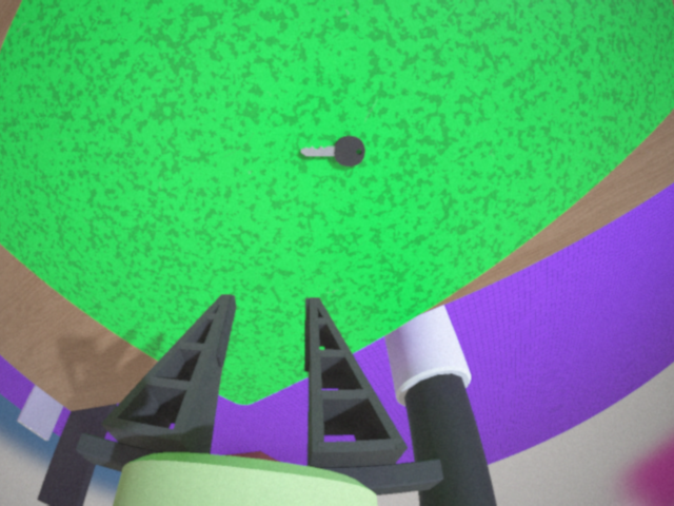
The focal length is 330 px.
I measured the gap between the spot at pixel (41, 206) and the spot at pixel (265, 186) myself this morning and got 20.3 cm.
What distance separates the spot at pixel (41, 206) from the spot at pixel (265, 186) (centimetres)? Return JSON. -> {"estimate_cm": 20.3}
